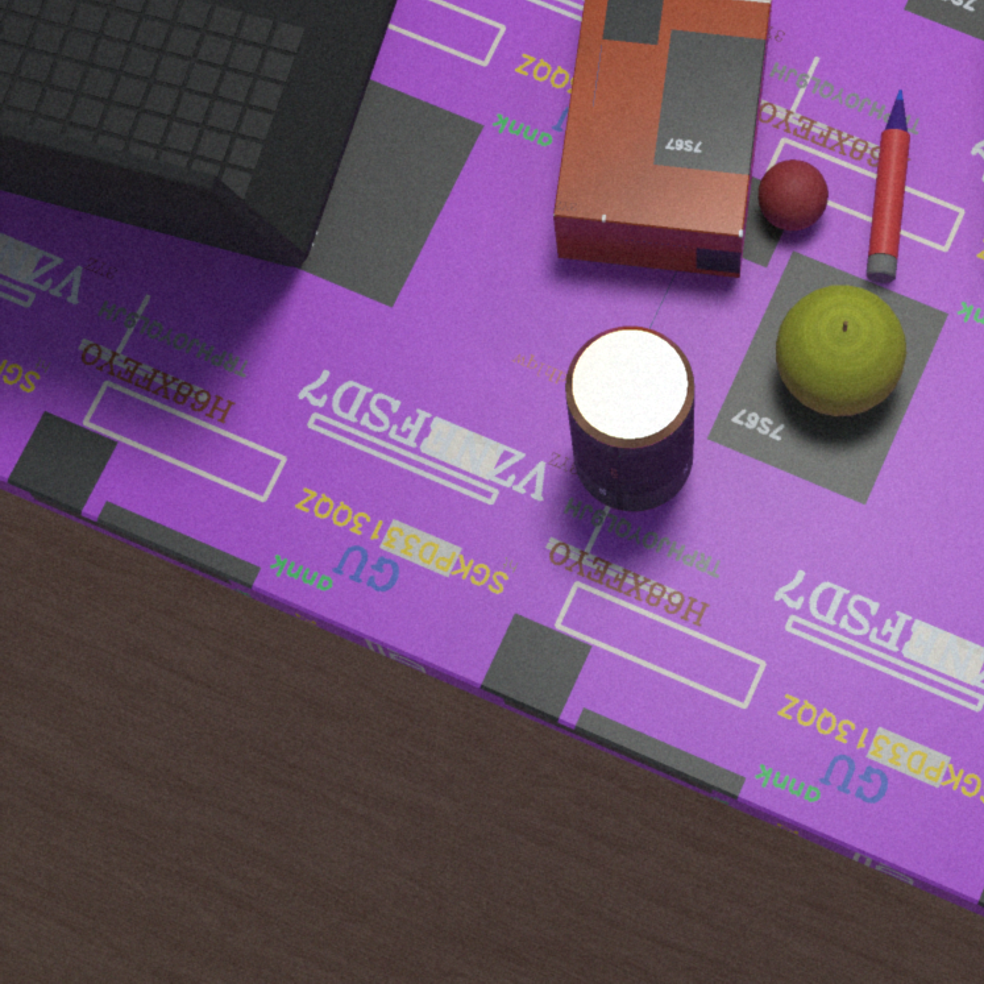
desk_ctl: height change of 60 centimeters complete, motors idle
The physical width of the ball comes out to 4 centimeters.
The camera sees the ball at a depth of 143 centimeters.
